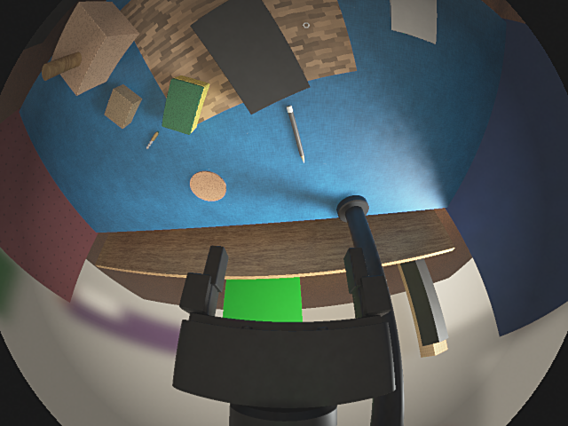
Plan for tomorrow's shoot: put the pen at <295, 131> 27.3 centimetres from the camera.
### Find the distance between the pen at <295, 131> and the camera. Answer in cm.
33.5 centimetres

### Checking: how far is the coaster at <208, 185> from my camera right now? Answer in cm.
43 centimetres

